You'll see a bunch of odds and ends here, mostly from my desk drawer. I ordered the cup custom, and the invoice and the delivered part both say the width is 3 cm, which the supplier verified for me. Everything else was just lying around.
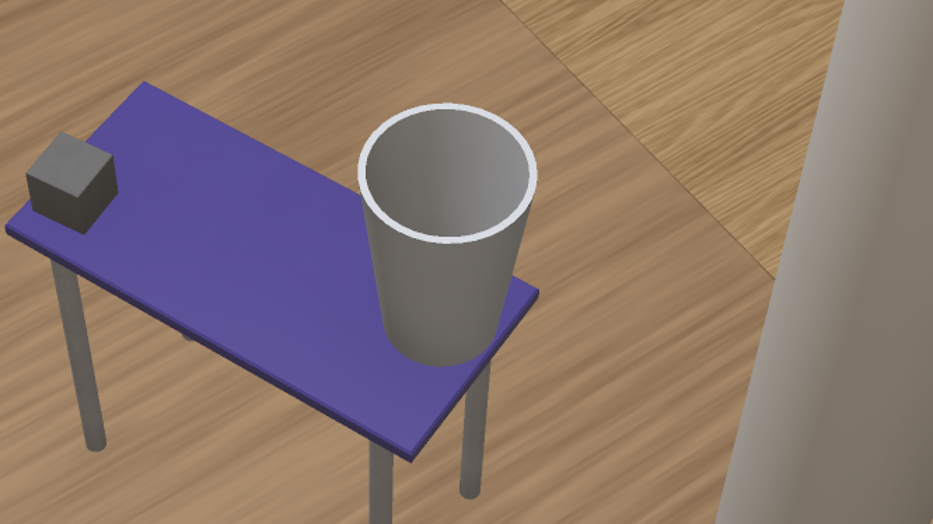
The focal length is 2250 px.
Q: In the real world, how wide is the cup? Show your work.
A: True span ≈ 3.0 cm (given)
Answer: 3.0 cm
